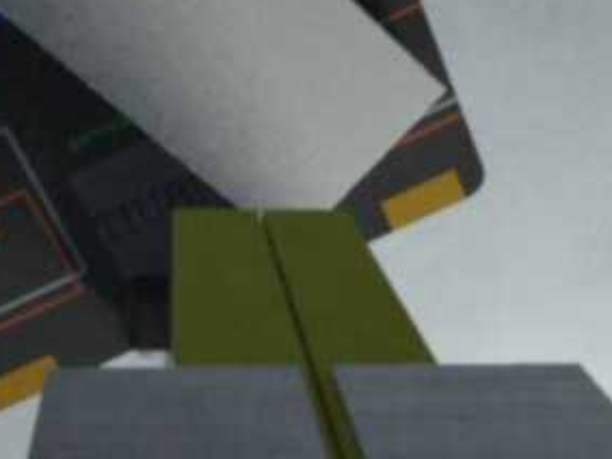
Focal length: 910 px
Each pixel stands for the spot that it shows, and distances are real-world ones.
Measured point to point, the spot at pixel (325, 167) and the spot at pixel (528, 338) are 193 mm apart.
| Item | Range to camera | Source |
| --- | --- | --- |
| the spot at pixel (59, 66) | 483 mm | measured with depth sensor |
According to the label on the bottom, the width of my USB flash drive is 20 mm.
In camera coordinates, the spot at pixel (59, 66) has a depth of 483 mm.
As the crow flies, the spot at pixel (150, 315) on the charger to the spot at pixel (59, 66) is 149 mm.
